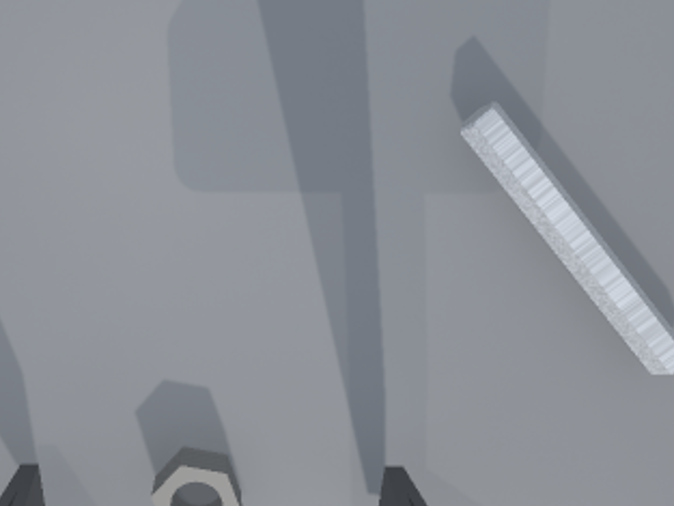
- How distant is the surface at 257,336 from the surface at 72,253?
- 4 centimetres
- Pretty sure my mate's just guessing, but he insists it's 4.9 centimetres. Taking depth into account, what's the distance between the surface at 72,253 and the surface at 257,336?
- 4 centimetres
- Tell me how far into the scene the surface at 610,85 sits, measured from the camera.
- 14 centimetres
